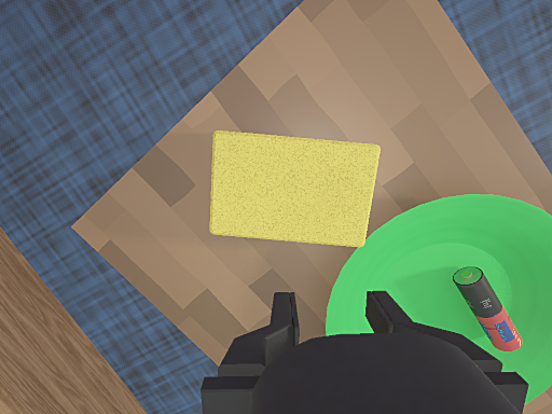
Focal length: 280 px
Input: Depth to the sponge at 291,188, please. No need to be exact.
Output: 7 in
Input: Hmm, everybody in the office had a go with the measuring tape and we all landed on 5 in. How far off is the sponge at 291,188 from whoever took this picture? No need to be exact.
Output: 5 in
